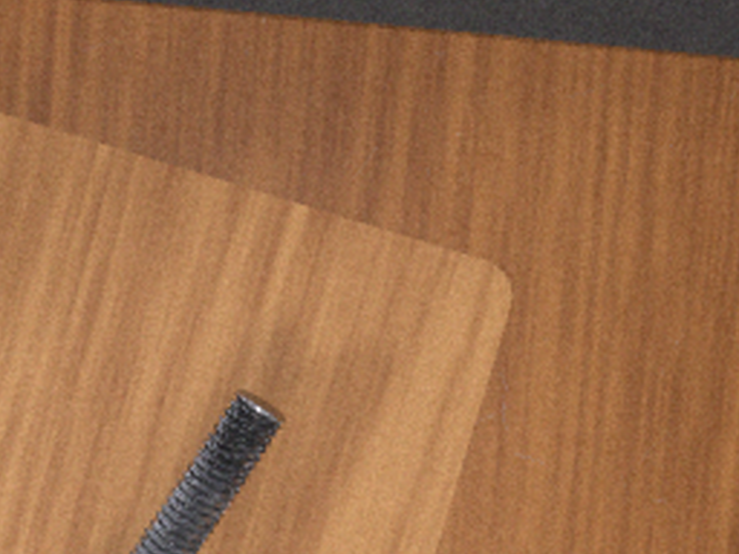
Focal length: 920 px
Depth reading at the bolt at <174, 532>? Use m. 0.289
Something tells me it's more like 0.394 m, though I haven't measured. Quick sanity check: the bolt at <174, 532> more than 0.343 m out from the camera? No
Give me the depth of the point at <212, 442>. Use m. 0.296
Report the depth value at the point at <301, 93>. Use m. 0.318
